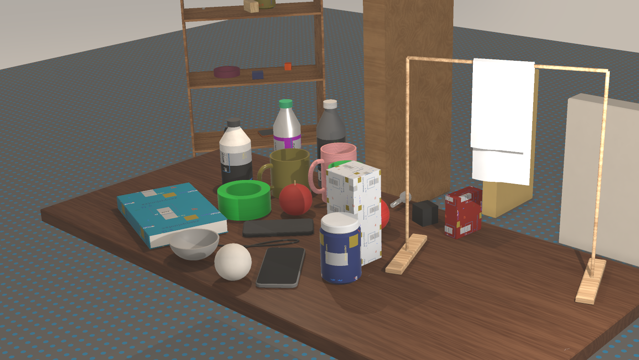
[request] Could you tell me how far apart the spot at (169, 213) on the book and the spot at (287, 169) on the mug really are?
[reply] 0.27 m
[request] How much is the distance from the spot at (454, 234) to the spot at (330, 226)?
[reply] 0.32 m
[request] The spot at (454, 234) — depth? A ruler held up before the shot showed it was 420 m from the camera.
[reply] 420 m can't be right. It looks like about 1.84 m.
